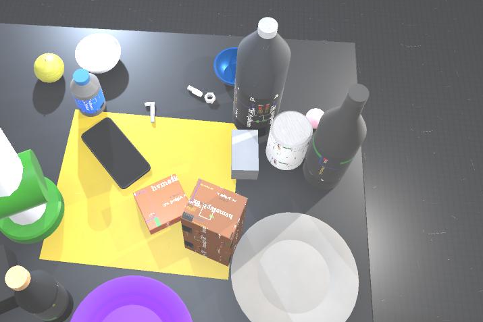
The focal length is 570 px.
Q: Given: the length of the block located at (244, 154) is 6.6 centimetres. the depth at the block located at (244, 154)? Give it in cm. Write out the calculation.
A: Physical span ≈ 6.6 cm (your figure)
Edges: (244, 129), (244, 179)
Span in the image = 179 - 129 = 50 px
Depth = focal length * physical span / span in the image = 570 * 6.6 / 50 = 75.2 cm
